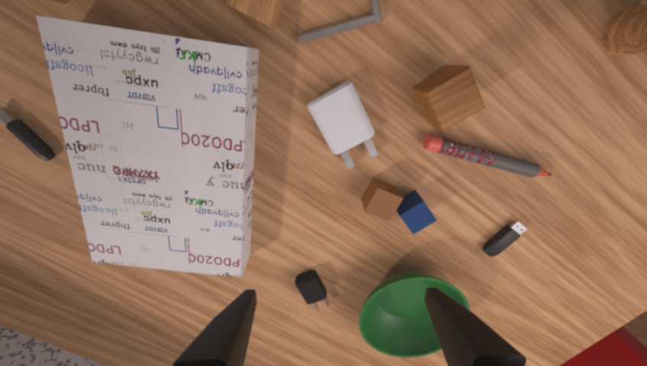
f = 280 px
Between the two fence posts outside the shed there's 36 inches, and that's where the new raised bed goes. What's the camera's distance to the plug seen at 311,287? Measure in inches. 11.5 inches
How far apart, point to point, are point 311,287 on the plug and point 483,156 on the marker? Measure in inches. 8 inches
